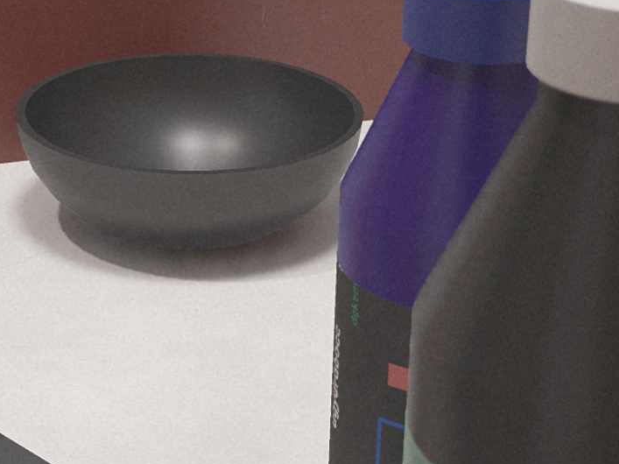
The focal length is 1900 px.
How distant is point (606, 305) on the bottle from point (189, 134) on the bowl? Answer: 40.7 cm.
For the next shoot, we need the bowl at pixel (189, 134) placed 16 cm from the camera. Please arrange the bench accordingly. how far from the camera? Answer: 65.9 cm.
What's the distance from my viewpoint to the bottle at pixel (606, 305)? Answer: 26.3 cm.
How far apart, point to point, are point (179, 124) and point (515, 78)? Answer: 30.9 cm.
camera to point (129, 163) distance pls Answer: 64.8 cm.
